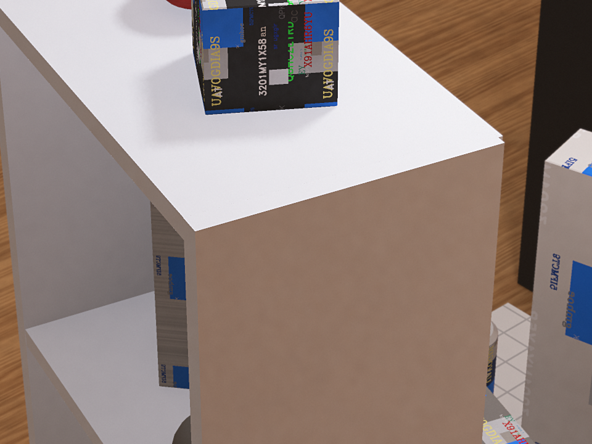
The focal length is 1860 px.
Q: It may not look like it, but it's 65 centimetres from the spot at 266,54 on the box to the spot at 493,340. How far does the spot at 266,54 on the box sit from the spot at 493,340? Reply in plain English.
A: Straight-line distance, the spot at 266,54 on the box to the spot at 493,340: 65 centimetres.
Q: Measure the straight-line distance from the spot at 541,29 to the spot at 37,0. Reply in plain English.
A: The spot at 541,29 and the spot at 37,0 are 219.4 centimetres apart.
